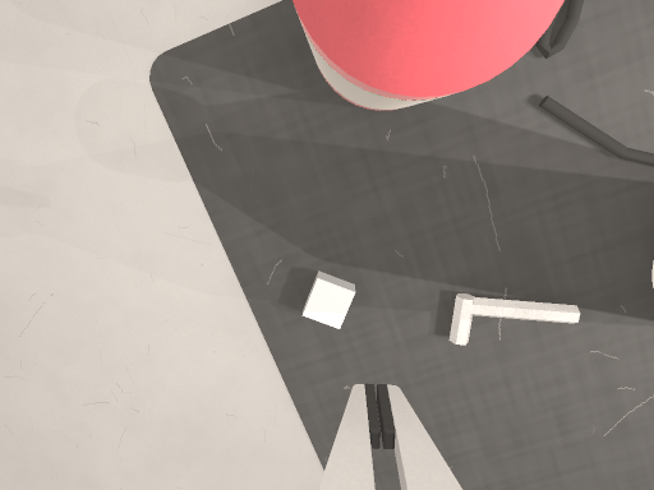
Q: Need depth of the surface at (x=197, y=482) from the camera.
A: around 25.4 centimeters
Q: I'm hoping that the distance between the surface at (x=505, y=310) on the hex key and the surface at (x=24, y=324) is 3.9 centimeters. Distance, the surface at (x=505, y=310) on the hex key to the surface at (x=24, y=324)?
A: around 23.6 centimeters
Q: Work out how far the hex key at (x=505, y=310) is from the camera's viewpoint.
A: around 21.4 centimeters
